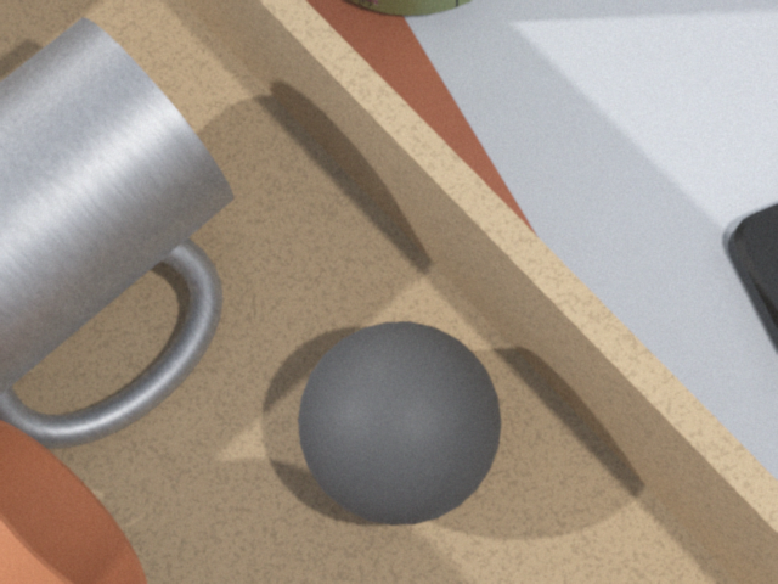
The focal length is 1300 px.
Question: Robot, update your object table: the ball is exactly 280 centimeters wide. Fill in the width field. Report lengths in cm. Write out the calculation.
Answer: 280 centimeters can't be right, so I'll go by the picture.
Distance ≈ 35.3 cm
Edge pixels: (328, 495), (470, 352)
Apparent size = √((470 - 328)² + (495 - 352)²) = 202 px
Real size = distance × apparent size / focal length = 35.3 × 202 / 1300 = 5.5 cm
